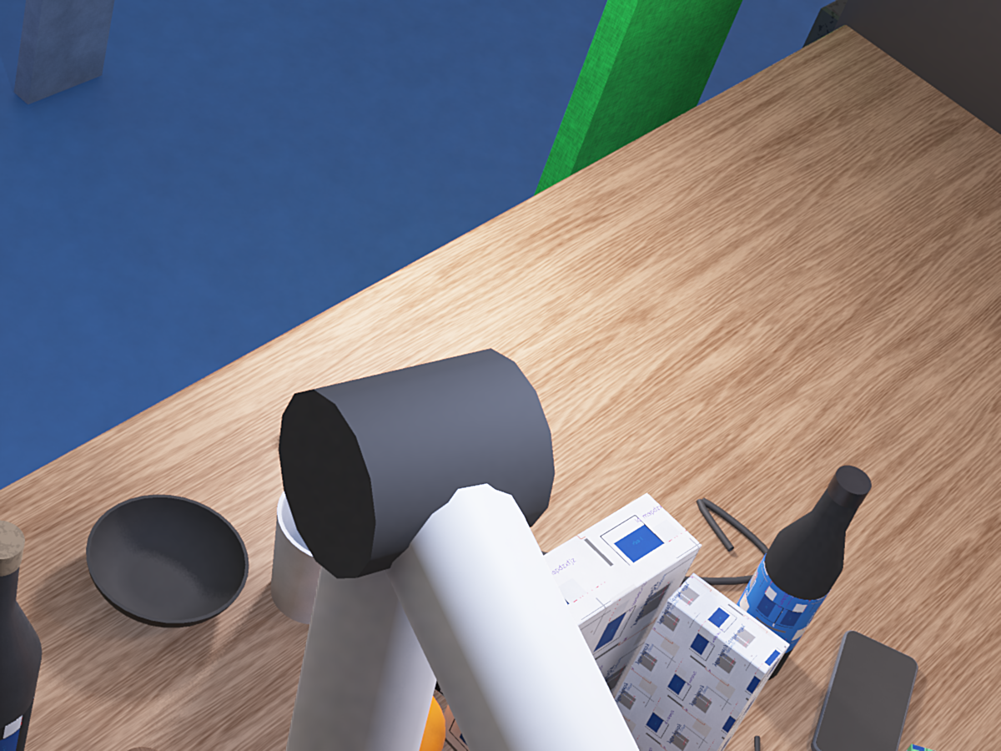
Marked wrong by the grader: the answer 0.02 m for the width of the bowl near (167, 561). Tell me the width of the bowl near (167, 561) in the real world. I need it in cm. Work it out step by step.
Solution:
Distance from the camera: about 157.6 cm
Edge pixels: (86, 547), (248, 574)
Size in the image = sqrt((248 - 86)^2 + (574 - 547)^2) = 164 px
Focal length: about 1990 px
Physical size = distance from the camera * size in the image / focal length = 157.6 * 164 / 1990 = 13.0 cm
